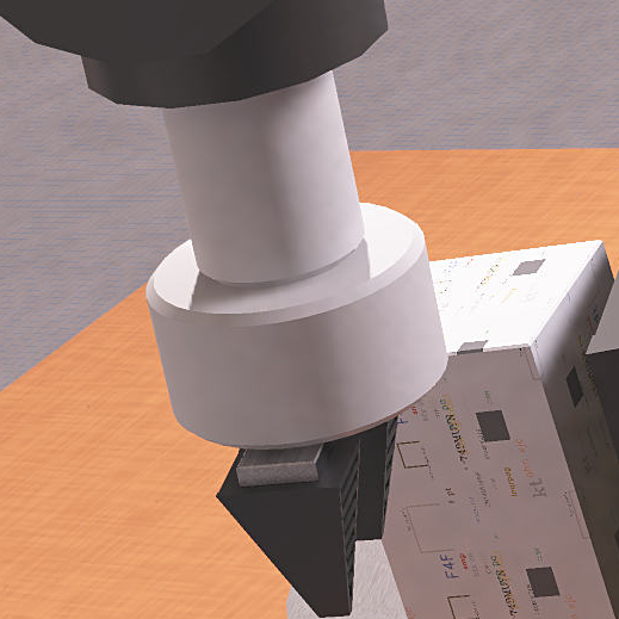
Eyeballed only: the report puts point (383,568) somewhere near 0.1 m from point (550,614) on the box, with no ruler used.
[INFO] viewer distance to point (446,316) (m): 1.177
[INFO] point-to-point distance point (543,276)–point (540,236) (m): 0.61
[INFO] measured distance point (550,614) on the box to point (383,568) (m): 0.324
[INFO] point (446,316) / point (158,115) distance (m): 3.392
